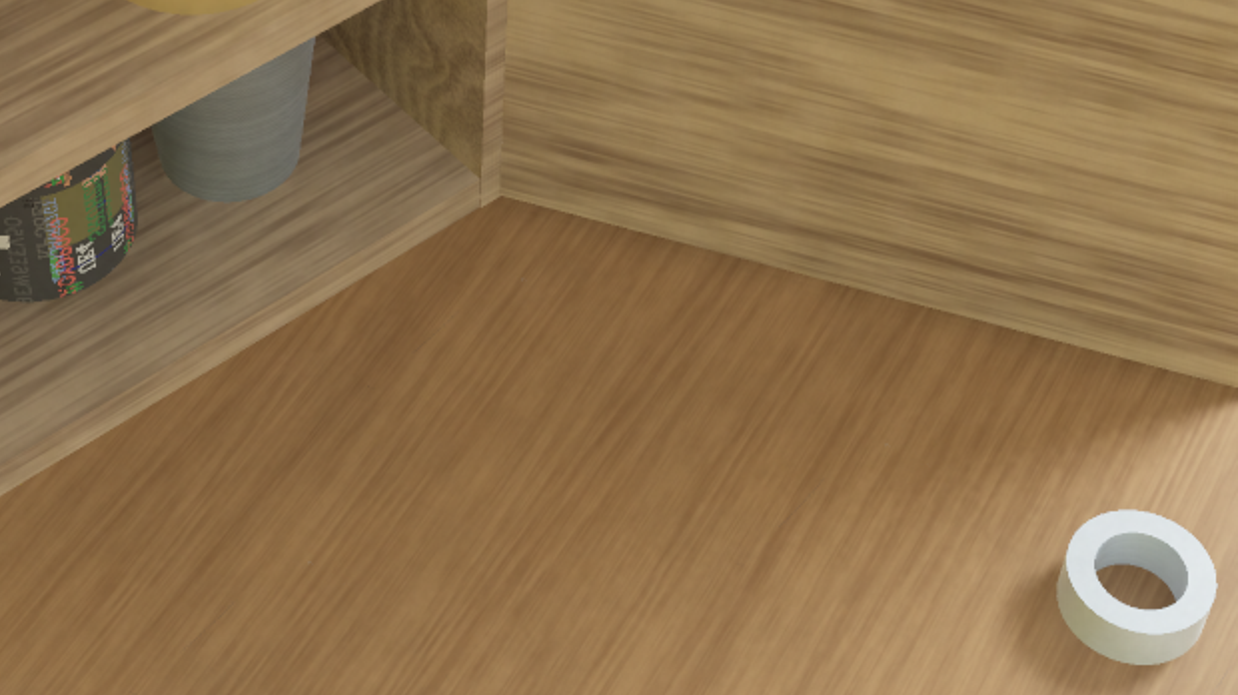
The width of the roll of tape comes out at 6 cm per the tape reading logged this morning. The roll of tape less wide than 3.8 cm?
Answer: No
